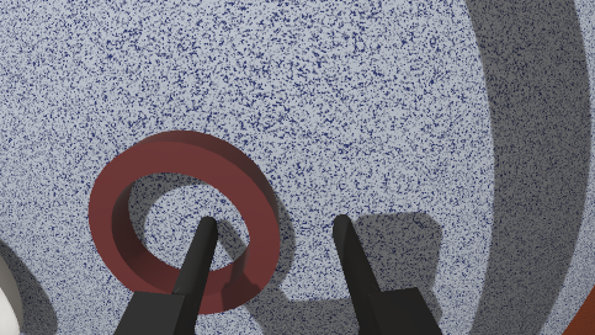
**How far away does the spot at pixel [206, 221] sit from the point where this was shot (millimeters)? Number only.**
149

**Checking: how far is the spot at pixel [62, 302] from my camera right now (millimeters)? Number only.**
190

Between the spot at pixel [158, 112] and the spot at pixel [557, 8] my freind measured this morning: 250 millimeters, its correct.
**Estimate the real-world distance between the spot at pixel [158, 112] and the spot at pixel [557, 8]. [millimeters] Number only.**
250

